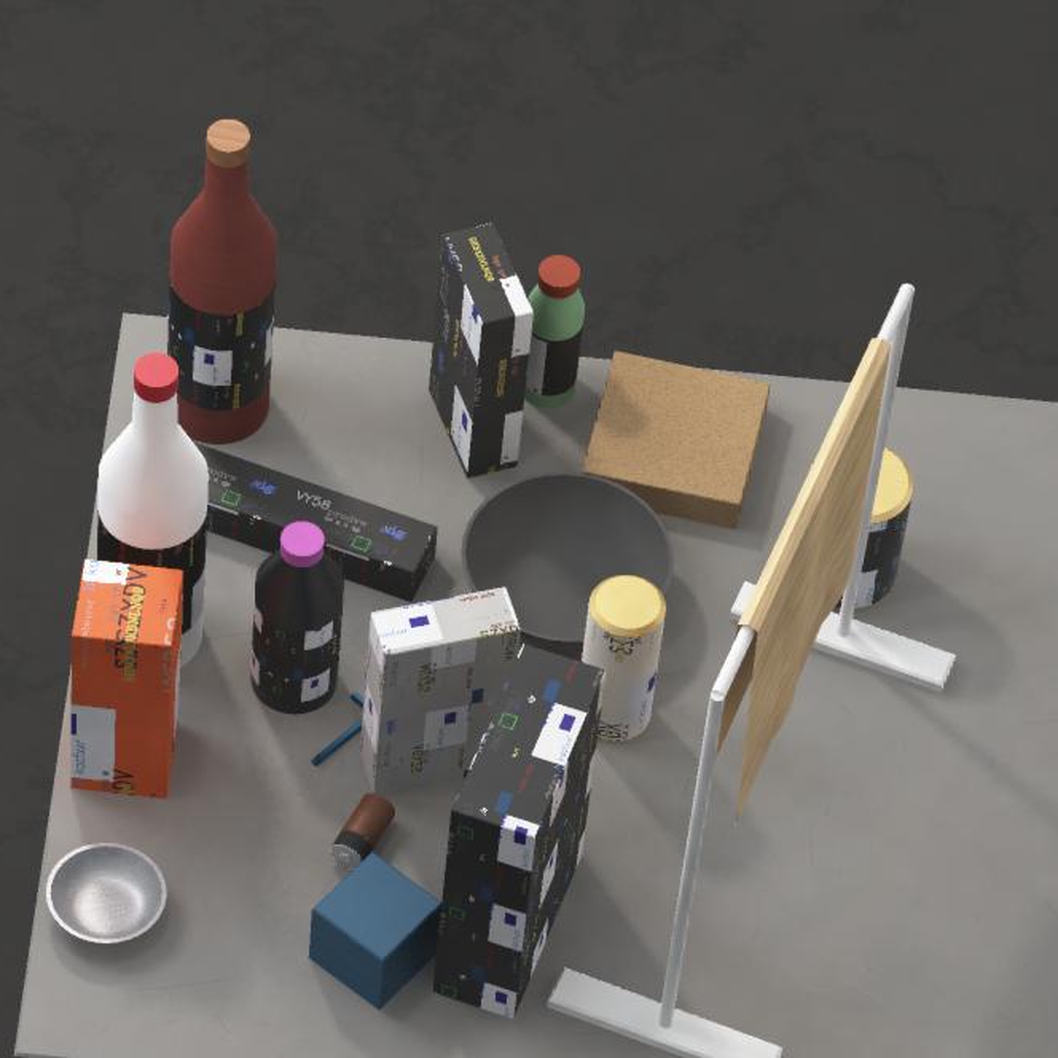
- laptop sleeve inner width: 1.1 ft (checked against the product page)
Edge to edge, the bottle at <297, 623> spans 0.2 ft.
